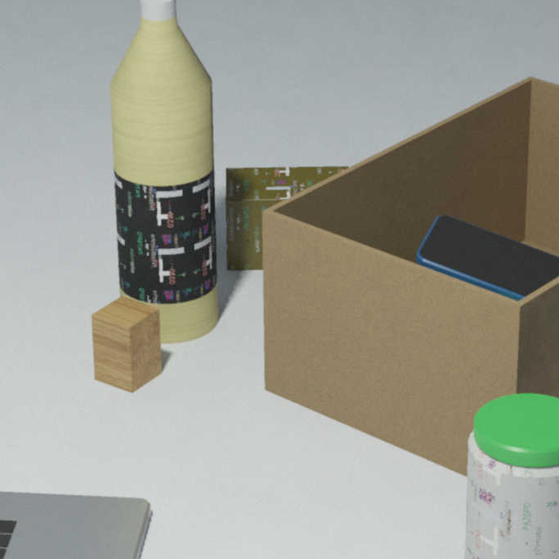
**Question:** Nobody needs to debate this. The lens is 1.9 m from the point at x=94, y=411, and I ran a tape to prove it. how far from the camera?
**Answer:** It's 1.9 m, as stated.

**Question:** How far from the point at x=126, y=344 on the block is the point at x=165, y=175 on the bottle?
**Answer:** It comes to 0.15 m.

